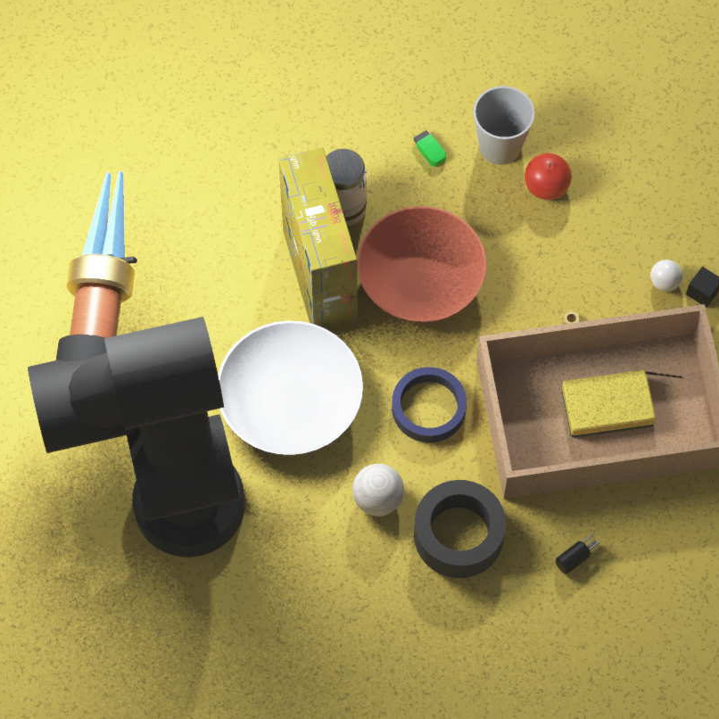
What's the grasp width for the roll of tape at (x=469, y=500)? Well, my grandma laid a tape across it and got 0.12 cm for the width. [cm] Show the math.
0.12 cm can't be right, so I'll go by the picture.
Distance ~ 297.7 cm
Edges: (414, 528), (505, 528)
Size in the image = 505 - 414 = 91 px
Focal length ~ 2350 px
Physical size = distance * size in the image / focal length = 297.7 * 91 / 2350 = 11.5 cm
